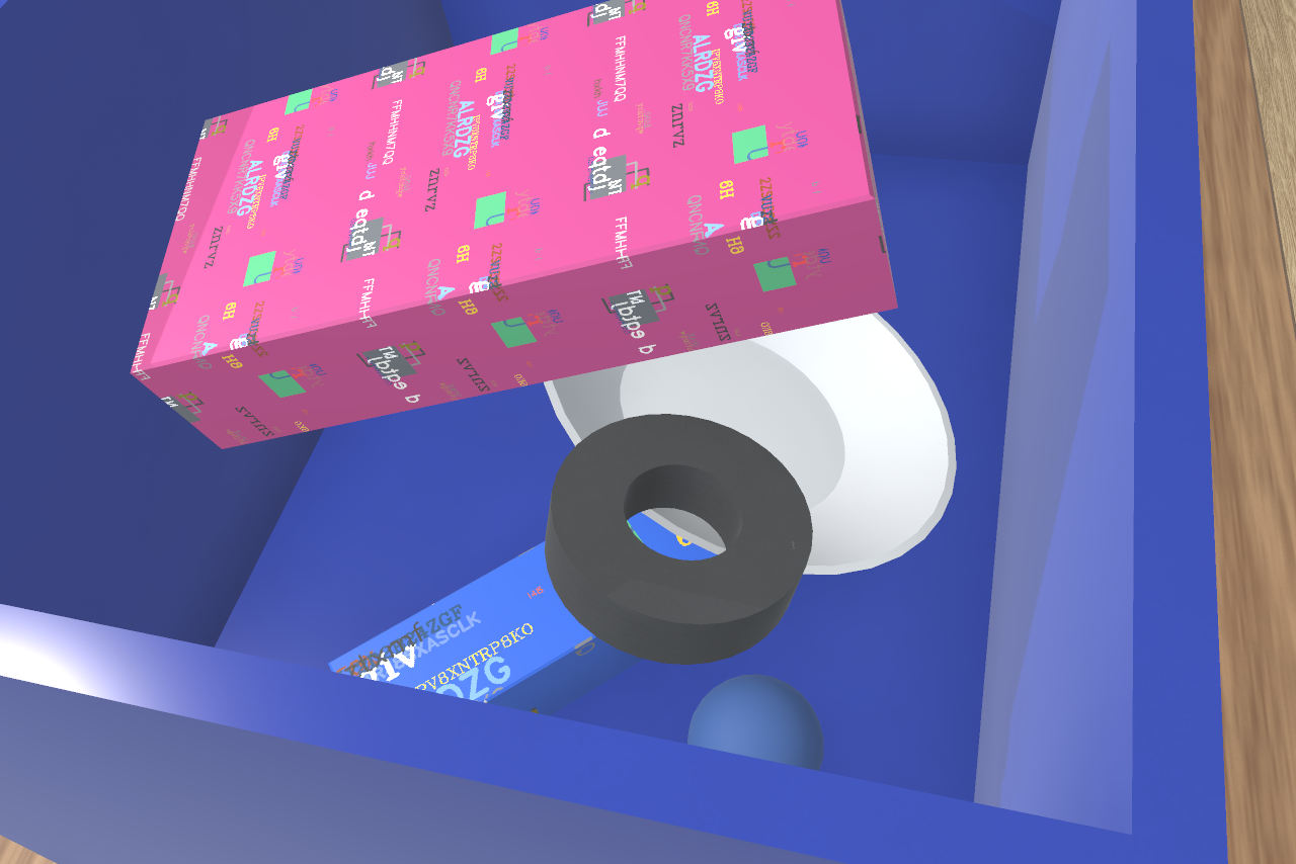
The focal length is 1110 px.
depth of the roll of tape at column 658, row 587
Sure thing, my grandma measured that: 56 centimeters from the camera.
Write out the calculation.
Distance ≈ 56.0 cm (as stated)
There's nothing to calculate: the depth is 56.0 cm.
